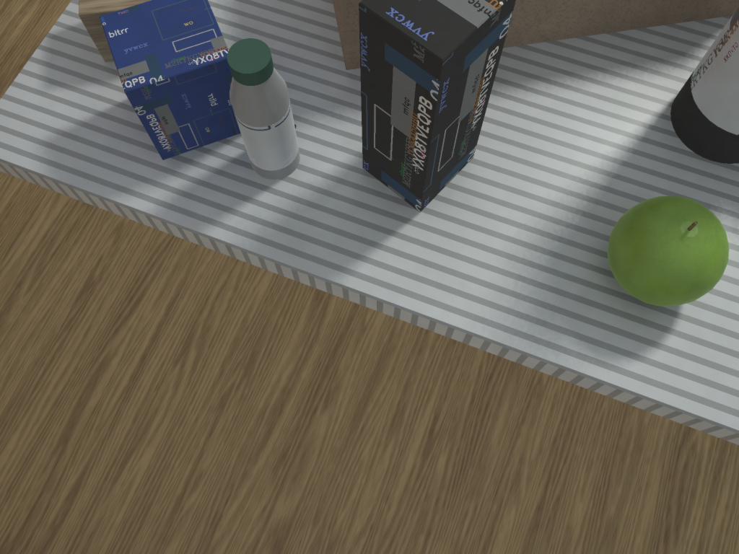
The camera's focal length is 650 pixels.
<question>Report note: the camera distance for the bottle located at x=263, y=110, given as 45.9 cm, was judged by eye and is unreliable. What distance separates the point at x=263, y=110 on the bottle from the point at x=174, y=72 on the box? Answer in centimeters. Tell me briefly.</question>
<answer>7.6 cm</answer>
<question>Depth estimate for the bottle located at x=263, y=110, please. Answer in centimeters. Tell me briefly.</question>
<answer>Roughly 47 cm from the viewpoint.</answer>
